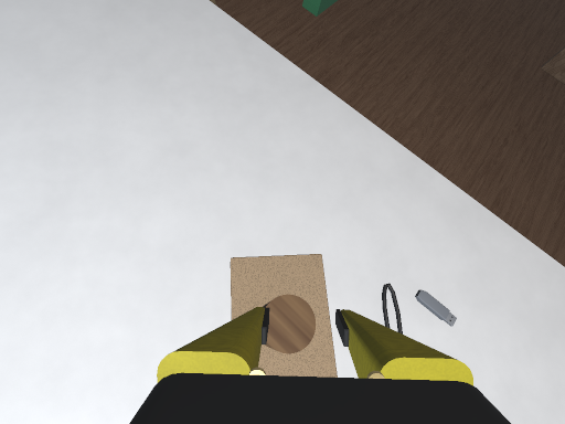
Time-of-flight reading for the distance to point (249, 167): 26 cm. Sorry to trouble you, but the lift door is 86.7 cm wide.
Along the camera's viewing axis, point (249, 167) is 26 cm out.
